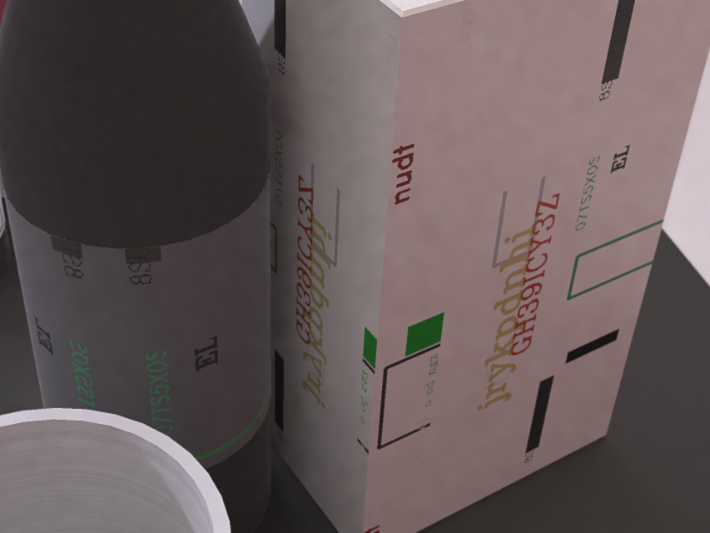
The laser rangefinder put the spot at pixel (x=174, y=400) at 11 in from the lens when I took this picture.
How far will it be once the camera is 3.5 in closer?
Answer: 7.5 in.
